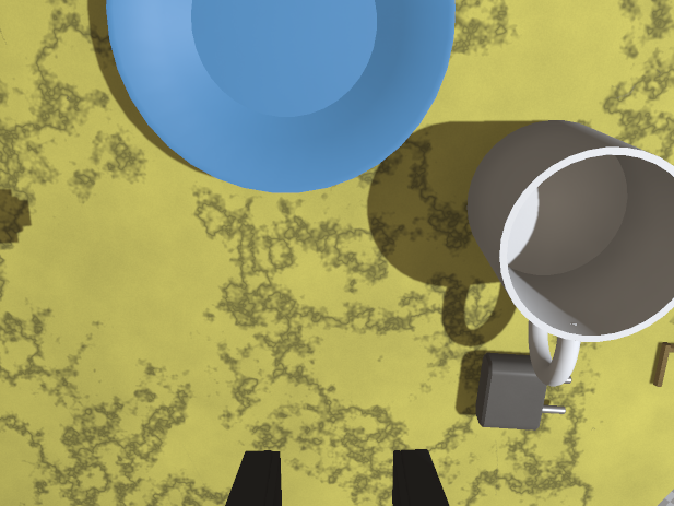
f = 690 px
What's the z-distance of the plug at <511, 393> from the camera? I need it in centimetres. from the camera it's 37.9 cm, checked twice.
37.9 cm
